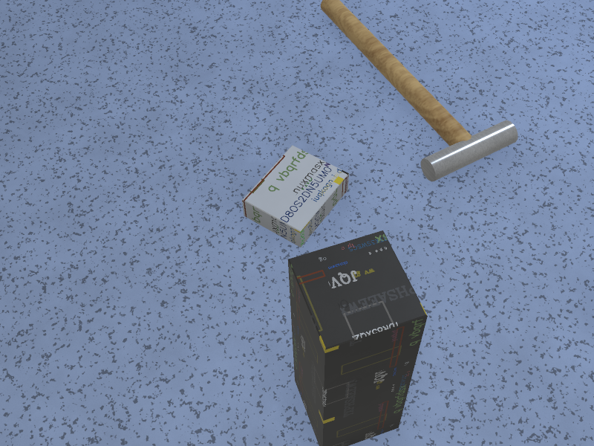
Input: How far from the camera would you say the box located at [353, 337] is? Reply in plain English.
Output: It's about 0.444 meters away.
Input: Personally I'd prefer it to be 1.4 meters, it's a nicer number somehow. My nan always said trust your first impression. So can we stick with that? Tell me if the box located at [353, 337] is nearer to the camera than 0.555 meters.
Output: Yes
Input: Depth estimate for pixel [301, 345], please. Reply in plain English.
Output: Pixel [301, 345] sits about 0.532 meters away.
